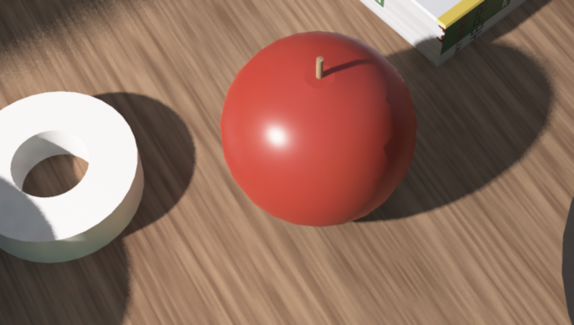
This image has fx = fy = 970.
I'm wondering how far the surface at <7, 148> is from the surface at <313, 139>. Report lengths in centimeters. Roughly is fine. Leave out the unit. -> 14
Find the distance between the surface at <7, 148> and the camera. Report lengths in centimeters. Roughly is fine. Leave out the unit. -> 40
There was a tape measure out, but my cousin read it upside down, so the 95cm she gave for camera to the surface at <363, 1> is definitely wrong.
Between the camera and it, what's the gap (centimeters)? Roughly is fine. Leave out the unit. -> 46
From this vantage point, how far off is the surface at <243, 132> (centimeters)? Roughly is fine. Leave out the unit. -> 36
